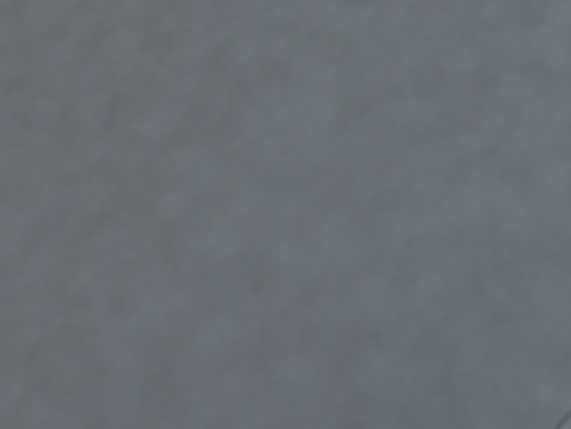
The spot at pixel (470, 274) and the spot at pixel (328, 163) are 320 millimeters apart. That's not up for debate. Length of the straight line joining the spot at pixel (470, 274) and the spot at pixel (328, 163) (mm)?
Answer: 320 millimetres
